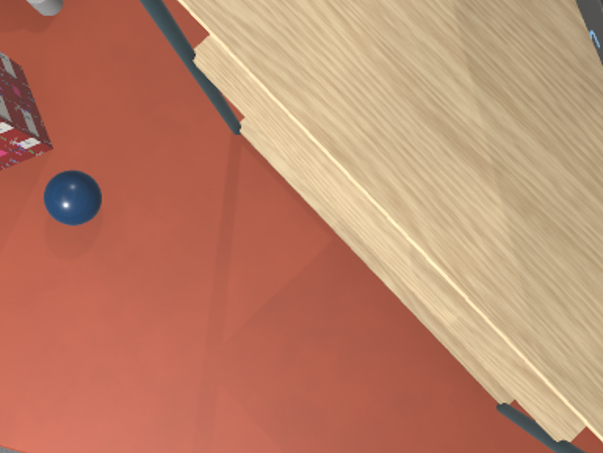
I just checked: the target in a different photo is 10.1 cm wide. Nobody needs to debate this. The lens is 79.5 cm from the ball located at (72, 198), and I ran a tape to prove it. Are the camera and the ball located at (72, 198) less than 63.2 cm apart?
no
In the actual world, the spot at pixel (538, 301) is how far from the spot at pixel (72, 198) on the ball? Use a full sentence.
The direct distance between the spot at pixel (72, 198) on the ball and the spot at pixel (538, 301) works out to 55.8 cm.
